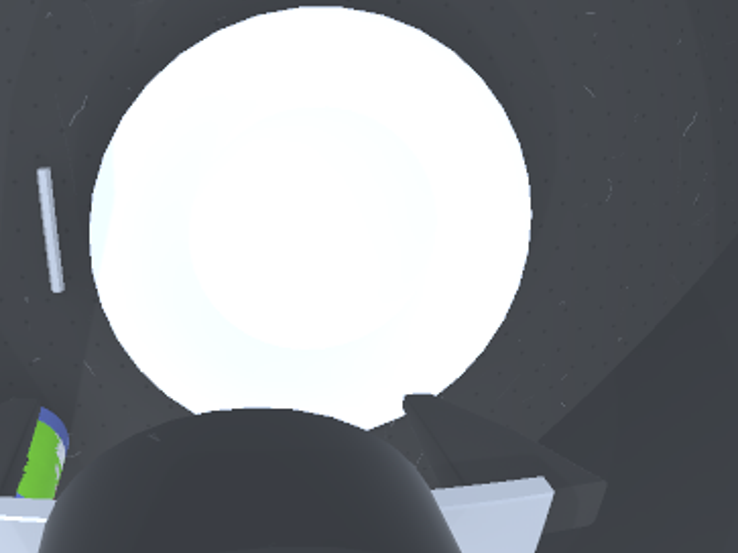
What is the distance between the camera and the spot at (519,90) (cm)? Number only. 39
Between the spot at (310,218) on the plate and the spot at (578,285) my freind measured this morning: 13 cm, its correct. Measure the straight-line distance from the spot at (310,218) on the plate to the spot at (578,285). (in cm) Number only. 13
